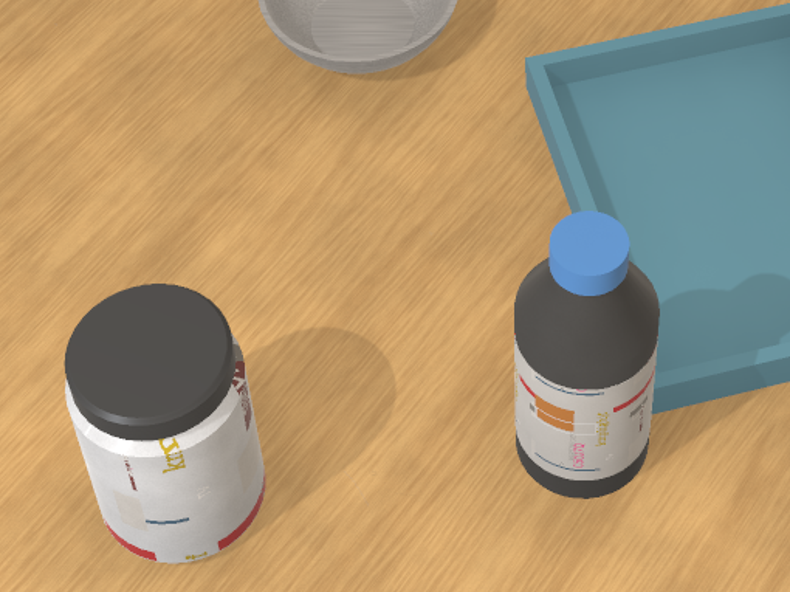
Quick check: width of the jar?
Around 67 mm across.
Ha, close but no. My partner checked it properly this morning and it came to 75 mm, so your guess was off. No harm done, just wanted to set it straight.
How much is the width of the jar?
Using the given value, 75 mm.
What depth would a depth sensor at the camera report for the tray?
The depth is 1057 mm.
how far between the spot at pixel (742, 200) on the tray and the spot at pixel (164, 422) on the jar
It comes to 354 mm.
